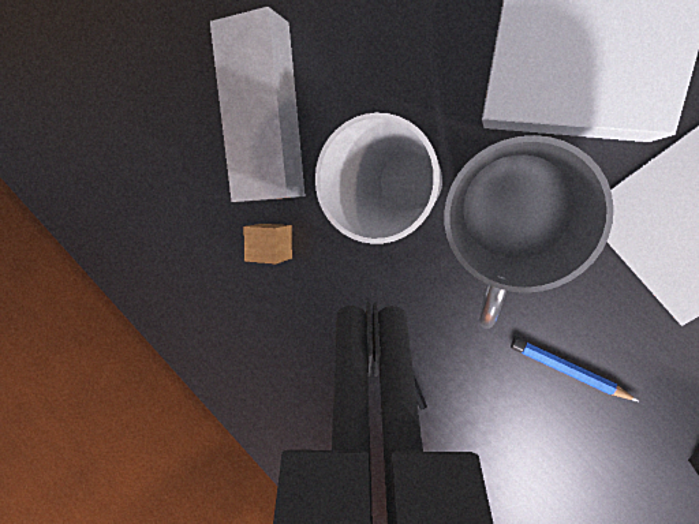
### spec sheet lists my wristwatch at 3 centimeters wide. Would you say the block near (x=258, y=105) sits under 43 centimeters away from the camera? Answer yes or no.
yes

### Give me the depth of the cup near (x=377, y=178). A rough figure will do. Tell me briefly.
Roughly 34 centimeters from the viewpoint.

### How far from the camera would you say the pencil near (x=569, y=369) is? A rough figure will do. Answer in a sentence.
Its depth is about 32 centimeters.

